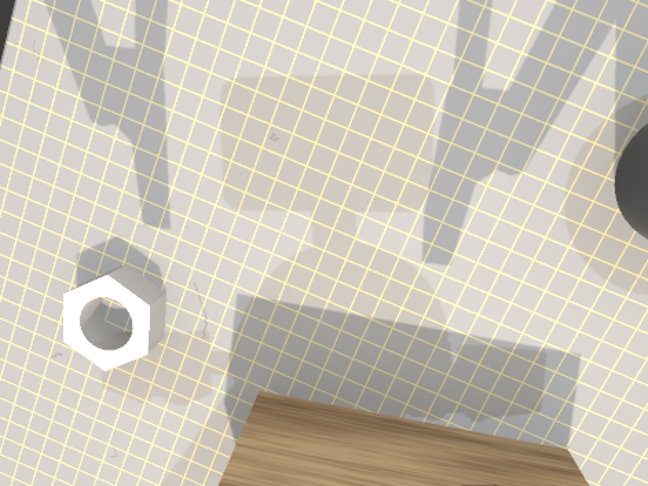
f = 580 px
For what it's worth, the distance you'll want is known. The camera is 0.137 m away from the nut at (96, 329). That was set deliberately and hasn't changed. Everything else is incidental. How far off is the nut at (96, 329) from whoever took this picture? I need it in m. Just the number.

0.137

